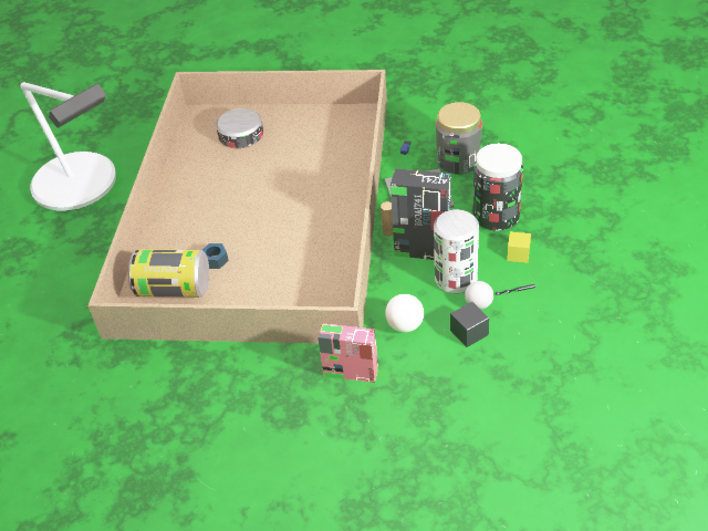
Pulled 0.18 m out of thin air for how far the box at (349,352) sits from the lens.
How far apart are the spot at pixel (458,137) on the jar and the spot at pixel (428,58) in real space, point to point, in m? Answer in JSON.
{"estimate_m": 0.38}

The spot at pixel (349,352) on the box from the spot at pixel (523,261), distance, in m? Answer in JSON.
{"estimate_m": 0.35}

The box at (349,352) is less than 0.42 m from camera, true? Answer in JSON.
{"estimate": false}

